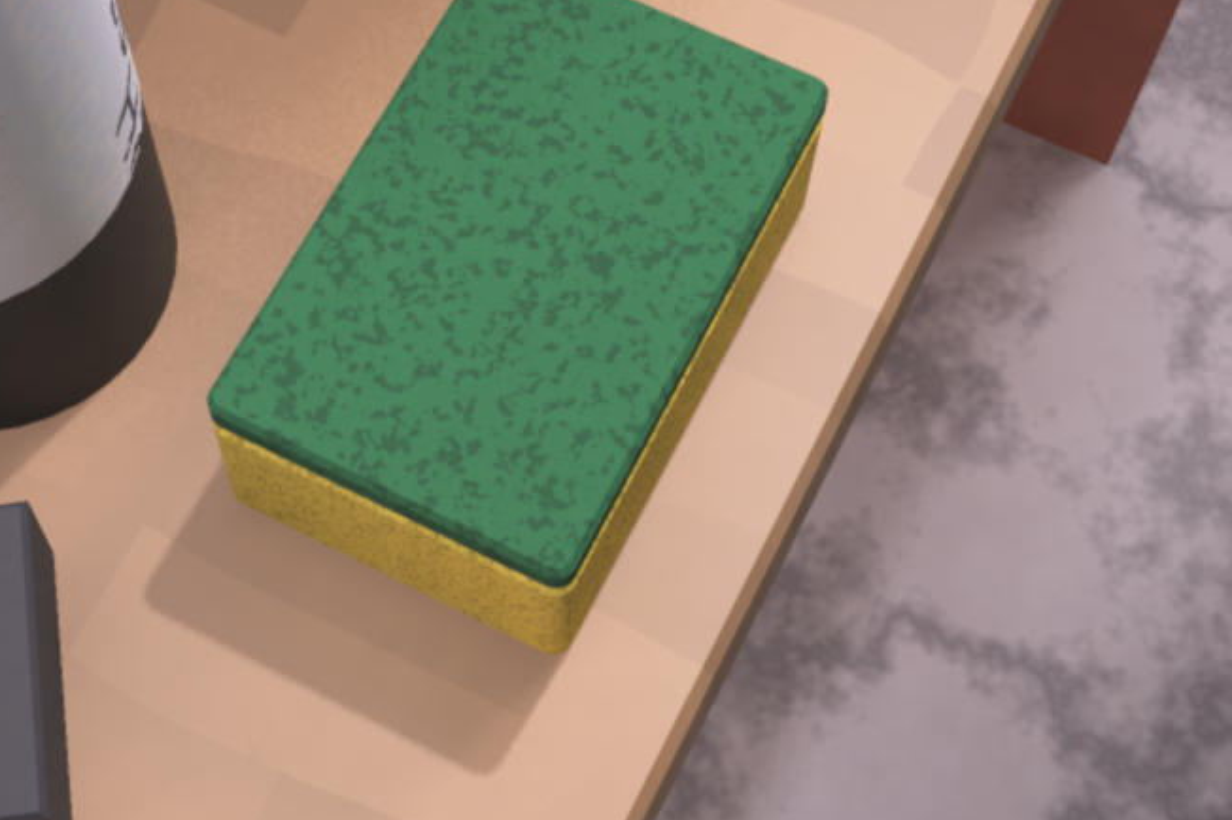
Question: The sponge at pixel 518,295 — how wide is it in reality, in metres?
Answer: I'd say 0.061 m.

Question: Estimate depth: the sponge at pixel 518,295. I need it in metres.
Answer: Somewhere near 0.338 m.

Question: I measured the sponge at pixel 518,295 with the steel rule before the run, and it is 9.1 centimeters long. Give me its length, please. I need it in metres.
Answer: It's 0.091 m long.

